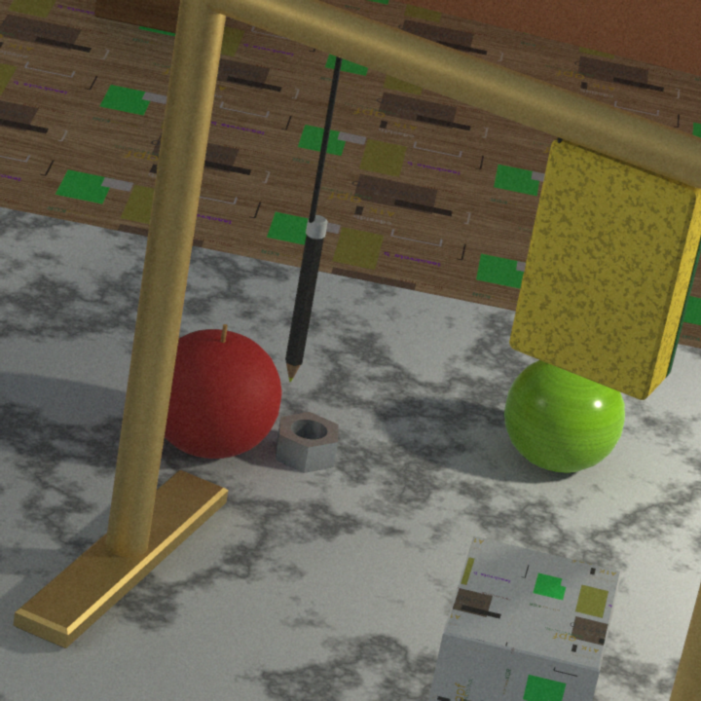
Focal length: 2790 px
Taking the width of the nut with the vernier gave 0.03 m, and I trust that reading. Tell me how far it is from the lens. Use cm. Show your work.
Actual span = 3.0 cm (your figure)
Endpoints: (278, 437), (336, 447)
Apparent span = √((336 - 278)² + (447 - 437)²) = 59 px
Distance = focal length × actual span / apparent span = 2790 × 3.0 / 59 = 141.9 cm
